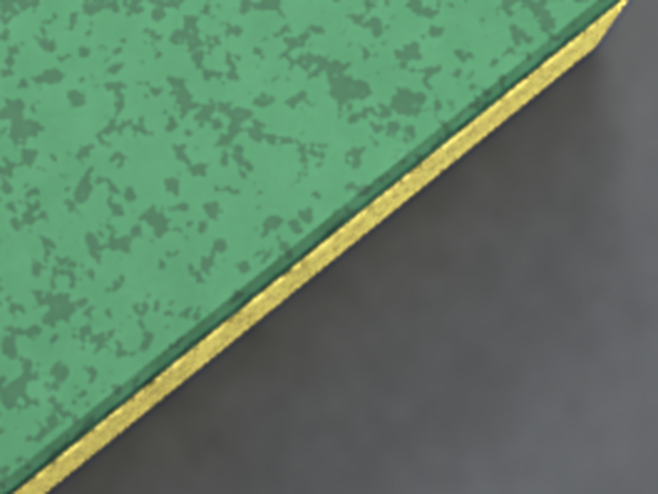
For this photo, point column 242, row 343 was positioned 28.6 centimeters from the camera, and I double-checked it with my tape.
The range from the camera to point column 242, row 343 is 28.6 centimeters.
